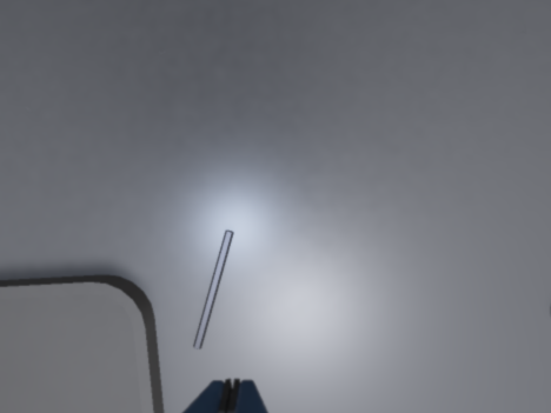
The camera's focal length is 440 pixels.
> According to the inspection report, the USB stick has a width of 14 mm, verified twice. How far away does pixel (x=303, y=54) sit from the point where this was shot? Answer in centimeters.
22 cm
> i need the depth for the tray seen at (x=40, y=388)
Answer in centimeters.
23.2 cm
